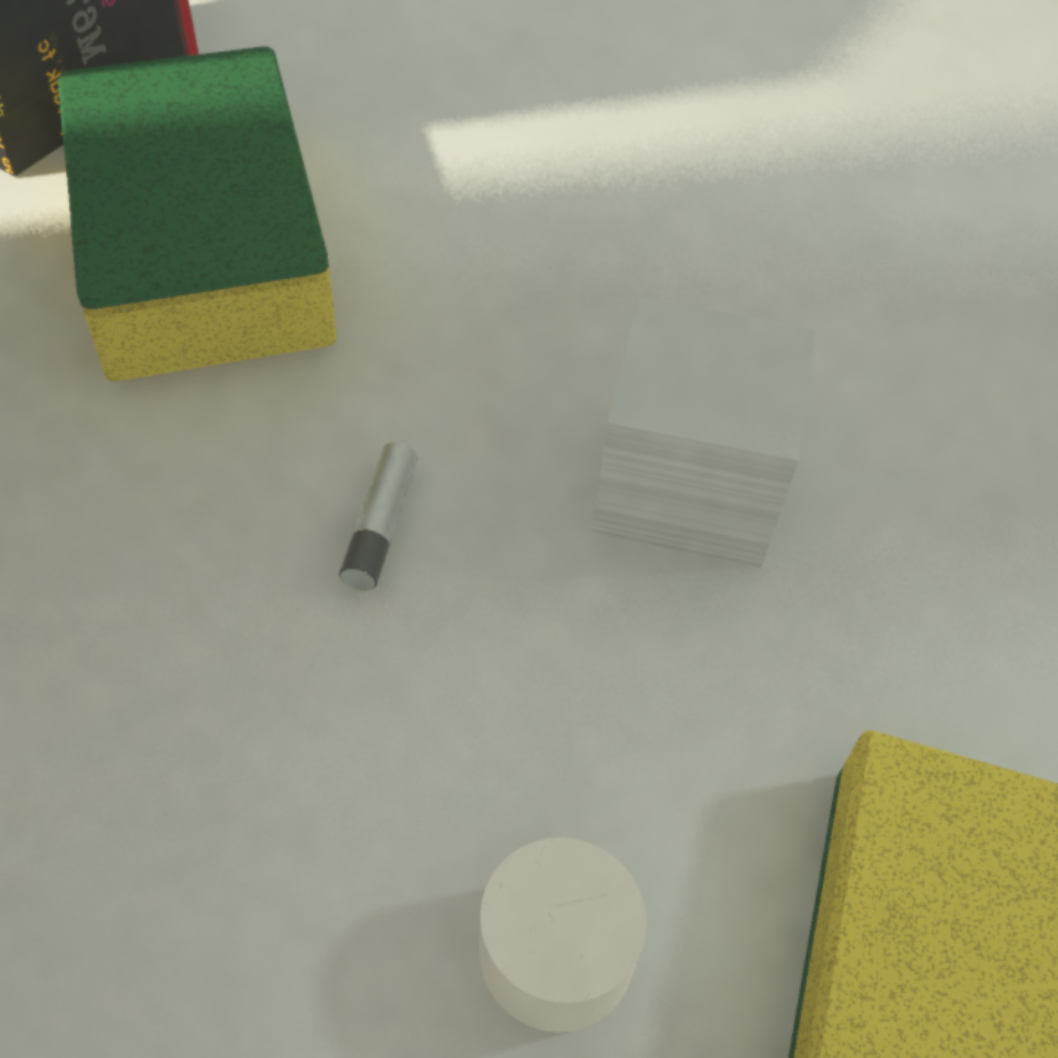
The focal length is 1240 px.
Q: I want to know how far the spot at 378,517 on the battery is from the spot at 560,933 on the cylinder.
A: 124 mm.
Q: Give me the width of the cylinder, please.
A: 34 mm.
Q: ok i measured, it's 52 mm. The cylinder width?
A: 52 mm.
